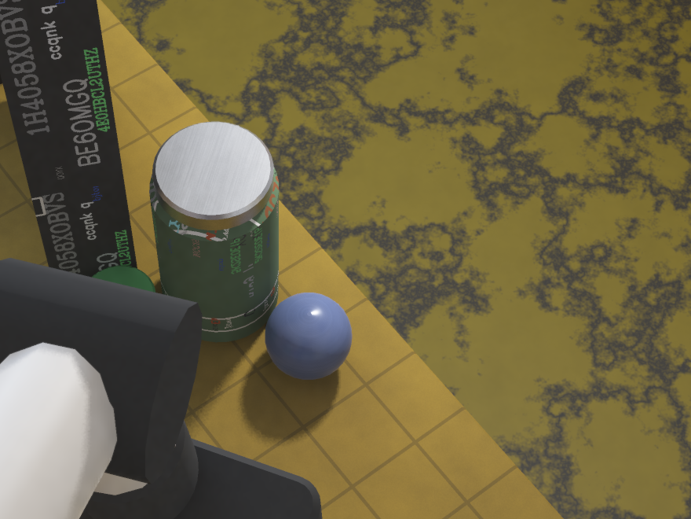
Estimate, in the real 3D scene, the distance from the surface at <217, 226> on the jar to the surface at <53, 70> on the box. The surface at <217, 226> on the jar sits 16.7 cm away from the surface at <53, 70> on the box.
16.7 cm

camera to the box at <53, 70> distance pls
89.4 cm

